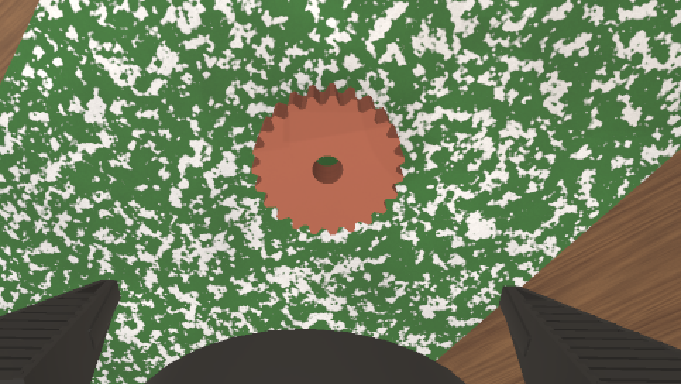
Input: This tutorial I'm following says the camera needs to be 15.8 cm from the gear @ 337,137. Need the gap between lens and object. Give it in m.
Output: Its depth is about 0.177 meters.
